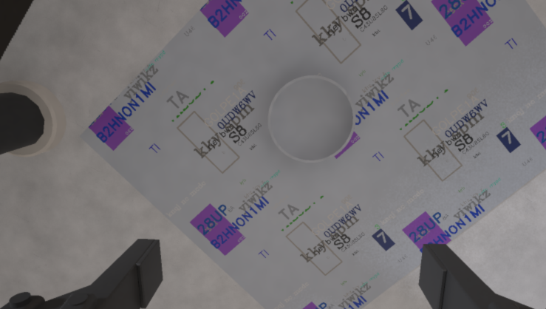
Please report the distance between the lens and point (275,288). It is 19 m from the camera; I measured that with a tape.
About 19.2 in, going by the photo. Is 19 m a typo?

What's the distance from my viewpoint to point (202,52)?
16.4 in.

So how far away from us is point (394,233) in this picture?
18.3 in.

